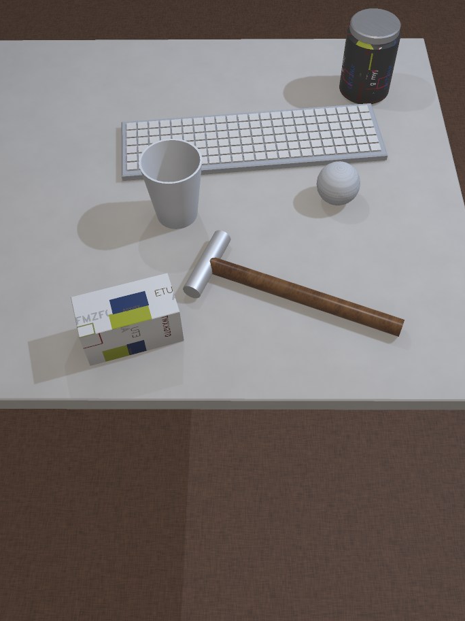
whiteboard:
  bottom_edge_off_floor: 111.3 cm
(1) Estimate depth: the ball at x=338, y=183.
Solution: Roughly 99.2 cm
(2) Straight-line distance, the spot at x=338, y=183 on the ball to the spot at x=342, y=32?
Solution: Roughly 190.4 cm
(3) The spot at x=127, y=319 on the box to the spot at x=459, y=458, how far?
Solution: Roughly 113.6 cm
